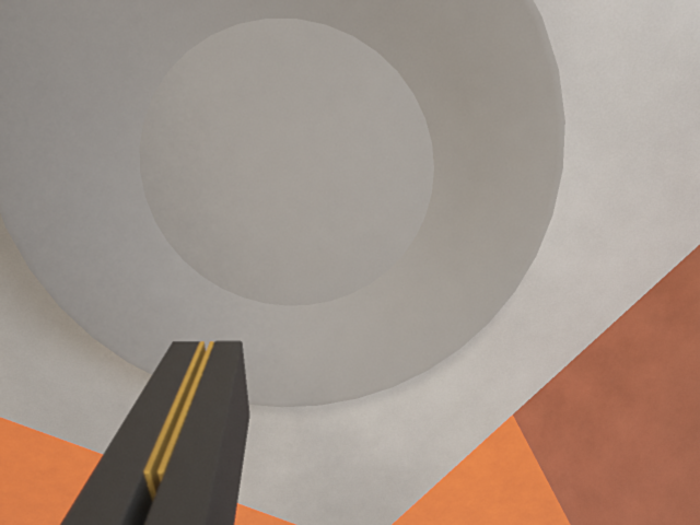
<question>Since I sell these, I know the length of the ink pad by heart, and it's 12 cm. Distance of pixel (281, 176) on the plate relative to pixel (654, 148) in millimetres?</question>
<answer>162 mm.</answer>
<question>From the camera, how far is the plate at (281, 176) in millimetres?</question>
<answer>184 mm.</answer>
